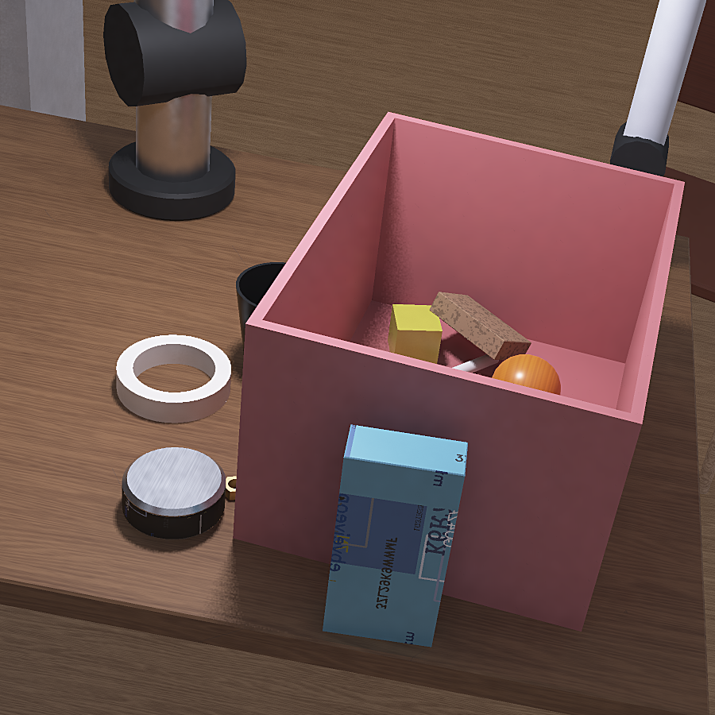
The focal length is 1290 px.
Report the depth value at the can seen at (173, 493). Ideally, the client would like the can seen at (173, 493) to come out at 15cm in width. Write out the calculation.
True size ~ 8.3 cm
Edges: (121, 493), (225, 493)
Size in pixels = 225 - 121 = 104 px
Distance = focal length * true size / size in pixels = 1290 * 8.3 / 104 = 103.0 cm
